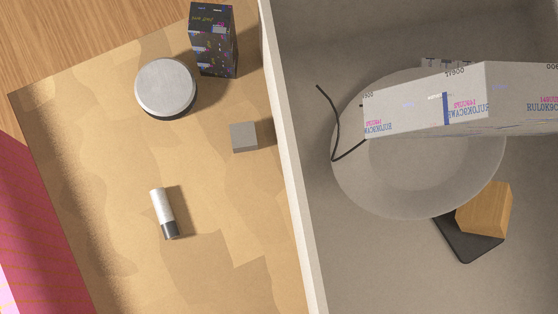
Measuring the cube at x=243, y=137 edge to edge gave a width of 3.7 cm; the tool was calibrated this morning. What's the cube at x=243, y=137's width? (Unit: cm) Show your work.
Real size = 3.7 cm (from the question)
There's nothing to calculate: the width is 3.7 cm.
